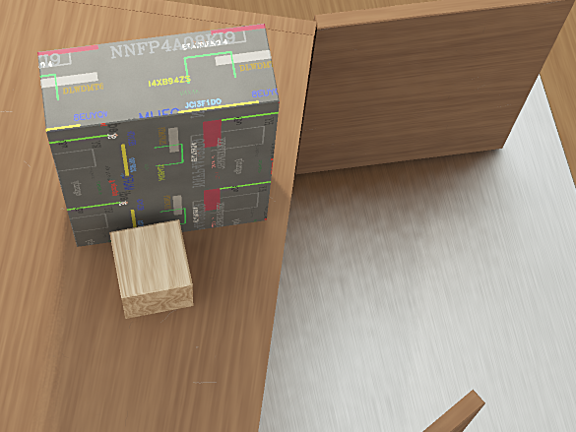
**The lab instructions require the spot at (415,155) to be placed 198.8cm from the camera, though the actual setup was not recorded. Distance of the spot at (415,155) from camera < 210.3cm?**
Yes

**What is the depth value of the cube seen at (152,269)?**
I'd estimate 95.2cm.

